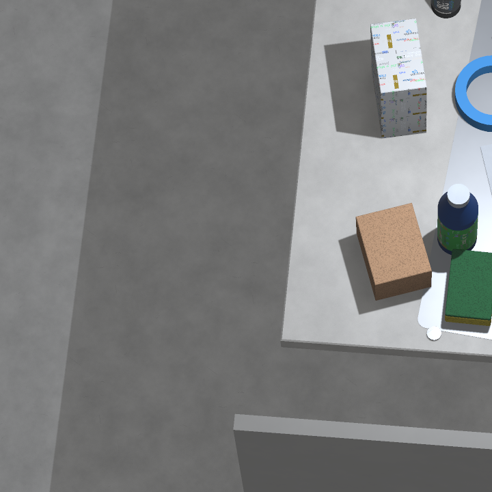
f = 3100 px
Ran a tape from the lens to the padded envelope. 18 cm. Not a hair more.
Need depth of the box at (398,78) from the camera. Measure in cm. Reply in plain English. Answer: Roughly 419 cm.
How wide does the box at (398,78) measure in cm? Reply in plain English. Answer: 7 cm
